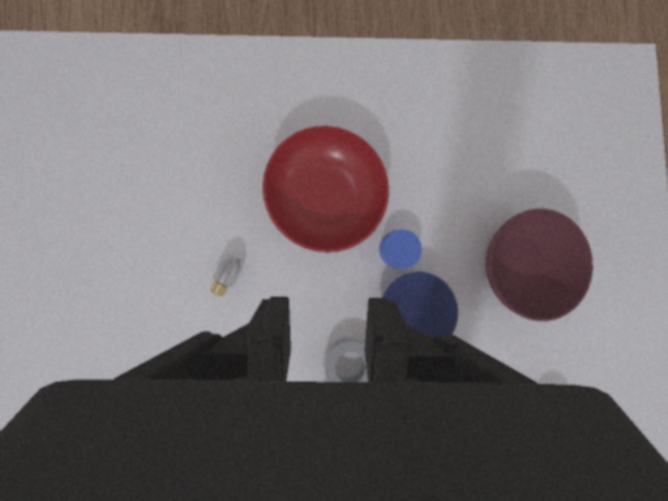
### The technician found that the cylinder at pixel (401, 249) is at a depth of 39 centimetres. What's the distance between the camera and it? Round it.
39 centimetres, as you mentioned.

